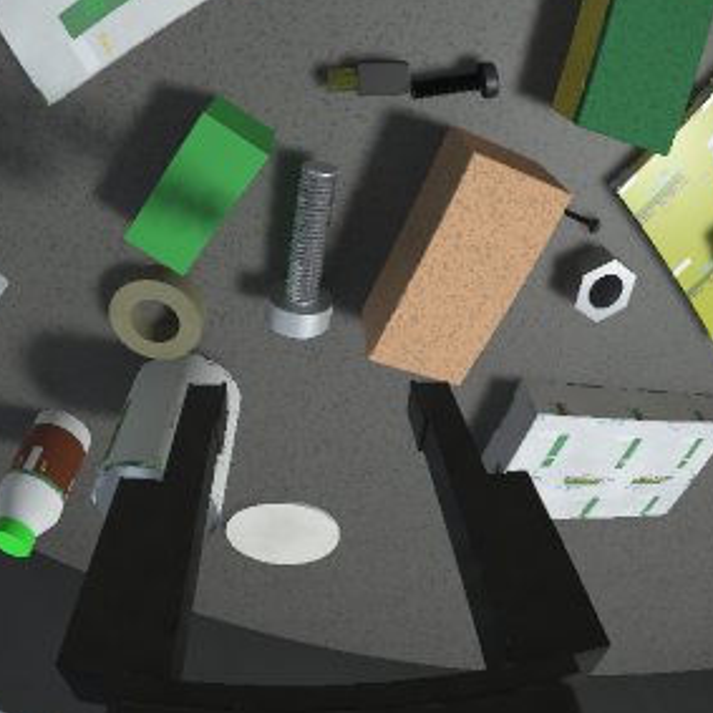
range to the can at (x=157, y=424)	0.305 m
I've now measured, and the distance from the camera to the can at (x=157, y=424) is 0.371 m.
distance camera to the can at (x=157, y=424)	0.371 m
